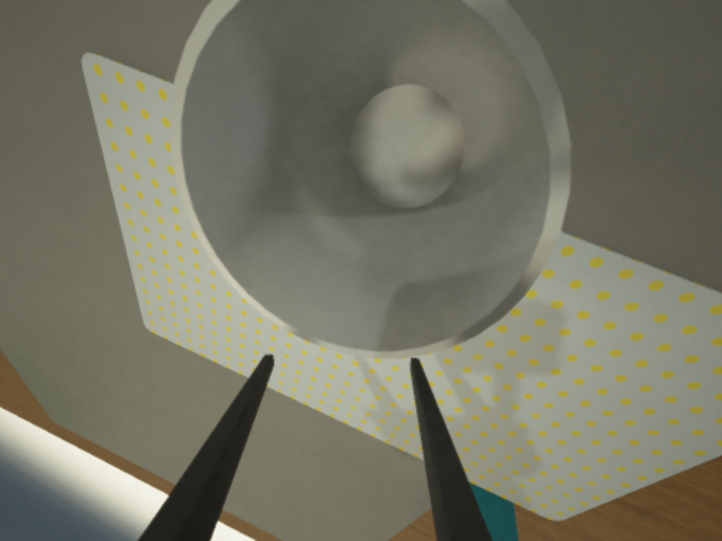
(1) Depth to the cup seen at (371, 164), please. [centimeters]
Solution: Roughly 15.1 centimeters from the viewpoint.
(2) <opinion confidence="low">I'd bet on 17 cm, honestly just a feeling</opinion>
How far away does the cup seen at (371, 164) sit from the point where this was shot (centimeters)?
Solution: I'd estimate 15.1 centimeters.
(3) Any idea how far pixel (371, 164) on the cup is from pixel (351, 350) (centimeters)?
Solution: Around 10.2 centimeters, point to point.
